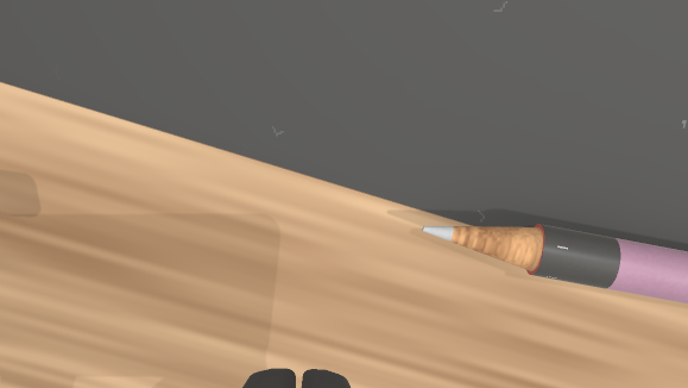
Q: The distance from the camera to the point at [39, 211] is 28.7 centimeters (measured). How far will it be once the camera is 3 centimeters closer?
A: 25.7 centimeters
